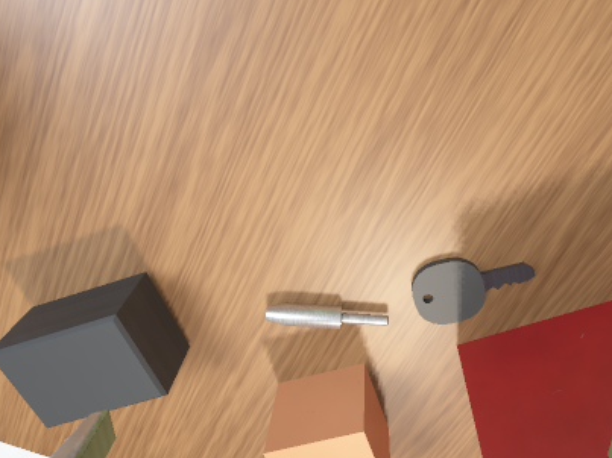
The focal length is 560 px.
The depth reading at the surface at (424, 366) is 8.8 in.
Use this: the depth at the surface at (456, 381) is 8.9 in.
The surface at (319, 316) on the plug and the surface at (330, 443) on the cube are 1.8 in apart.
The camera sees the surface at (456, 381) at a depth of 8.9 in.
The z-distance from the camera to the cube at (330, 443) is 7.7 in.
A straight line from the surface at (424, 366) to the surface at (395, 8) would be 5.3 in long.
